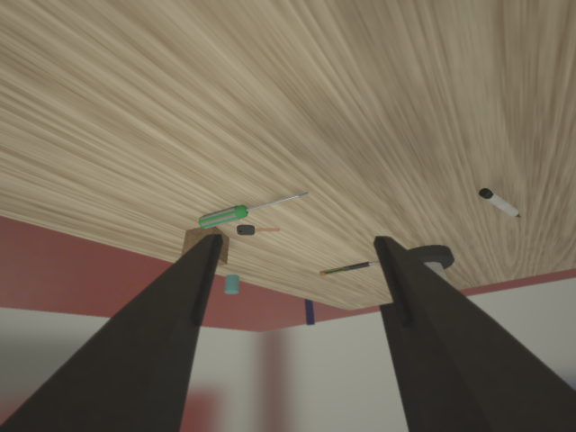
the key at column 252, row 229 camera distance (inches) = 11.7
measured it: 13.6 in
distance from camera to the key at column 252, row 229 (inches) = 13.6
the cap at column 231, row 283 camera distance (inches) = 19.5
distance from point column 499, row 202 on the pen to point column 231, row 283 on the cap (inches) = 17.6
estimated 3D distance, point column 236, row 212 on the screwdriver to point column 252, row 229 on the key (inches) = 2.4
